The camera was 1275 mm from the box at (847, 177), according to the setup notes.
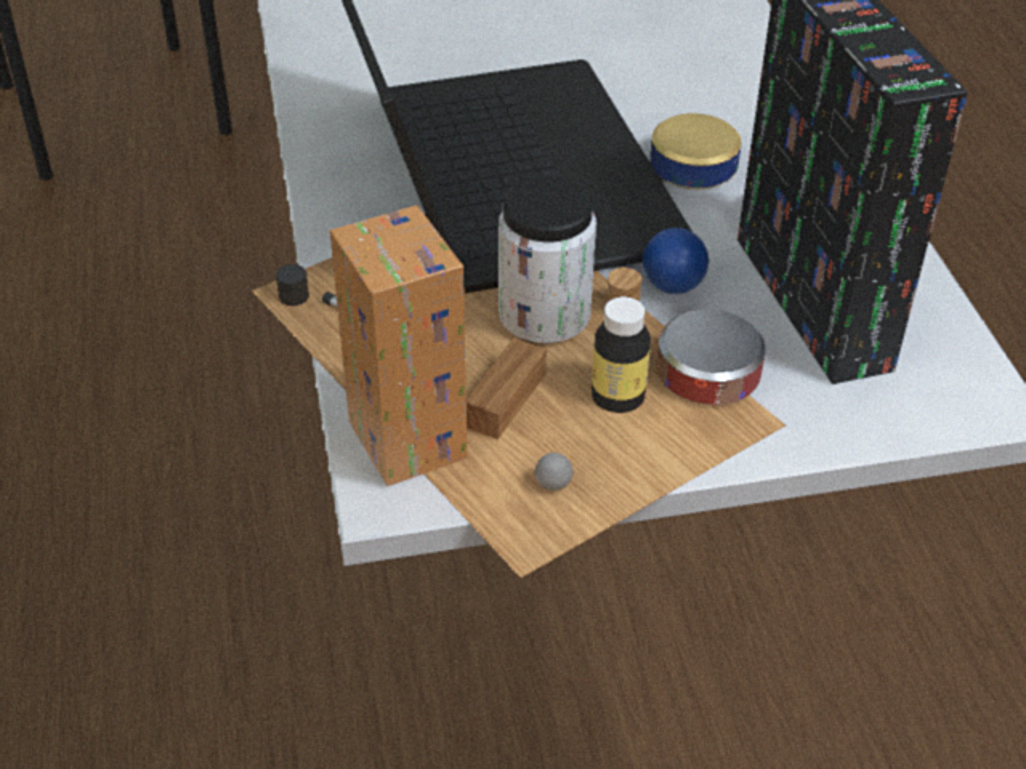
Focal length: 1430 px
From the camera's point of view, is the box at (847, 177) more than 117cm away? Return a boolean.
True
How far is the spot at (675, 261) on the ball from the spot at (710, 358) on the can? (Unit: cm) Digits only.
13.3
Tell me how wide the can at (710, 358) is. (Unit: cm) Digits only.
9.9
